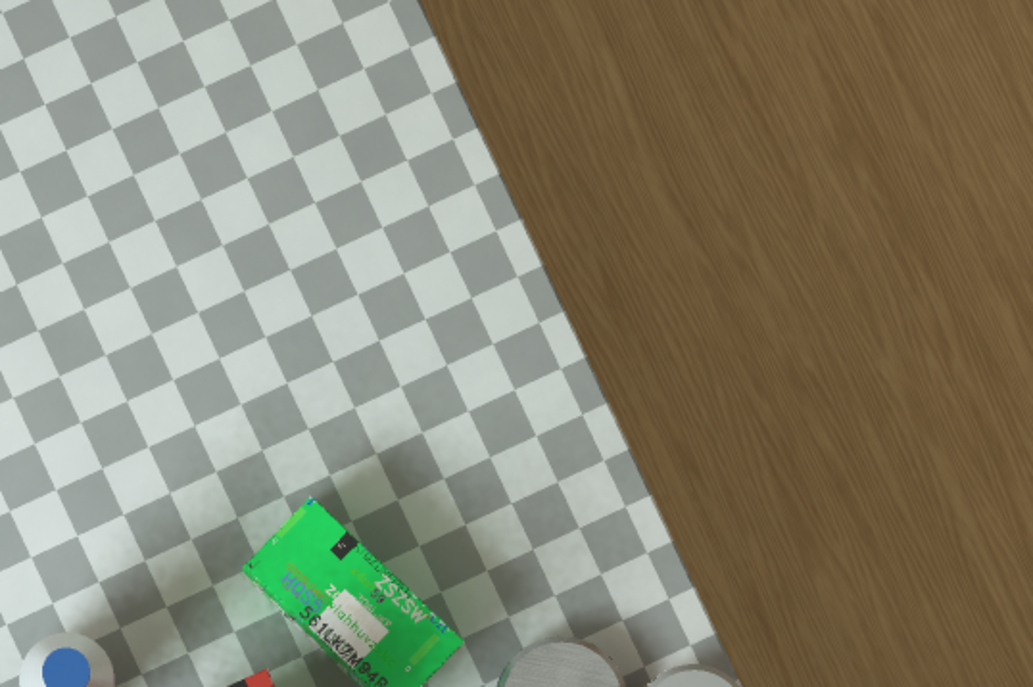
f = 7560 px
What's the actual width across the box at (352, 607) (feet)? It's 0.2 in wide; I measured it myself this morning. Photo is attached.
It looks closer to 0.2 feet, so I'd double-check that 0.2 in.

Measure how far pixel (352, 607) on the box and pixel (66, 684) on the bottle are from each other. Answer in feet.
0.8 feet

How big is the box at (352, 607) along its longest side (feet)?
0.4 feet

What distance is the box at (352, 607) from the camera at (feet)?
15.9 feet

